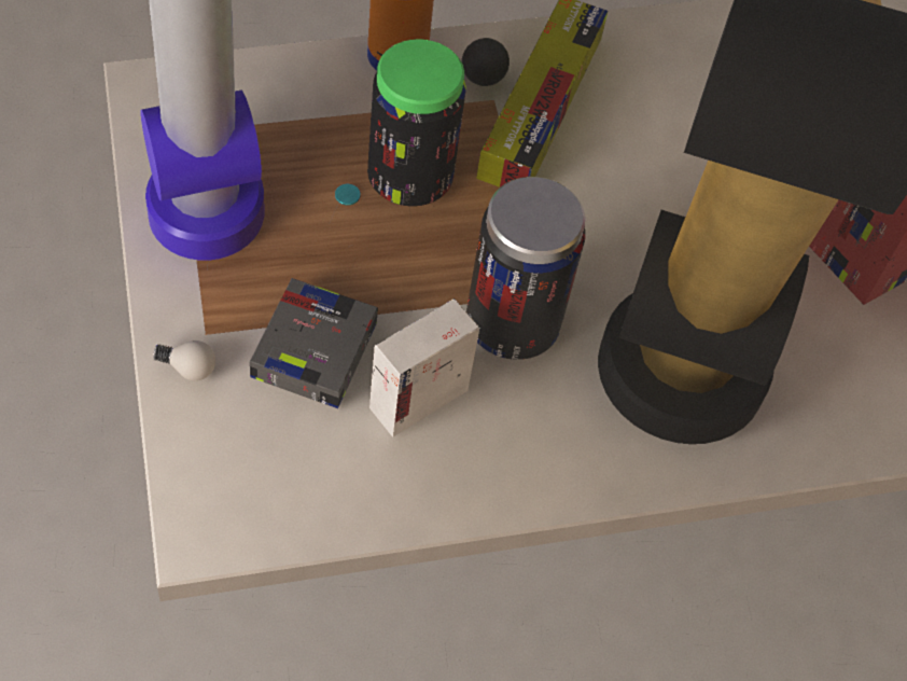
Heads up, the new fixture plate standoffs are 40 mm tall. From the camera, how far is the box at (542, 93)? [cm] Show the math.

Actual size ≈ 5.0 cm
Edge pixels: (516, 82), (567, 107)
Size in pixels = √((567 - 516)² + (107 - 82)²) = 57 px
Focal length ≈ 1490 px
Distance from the camera = focal length · actual size / size in pixels = 1490 · 5.0 / 57 = 130.7 cm
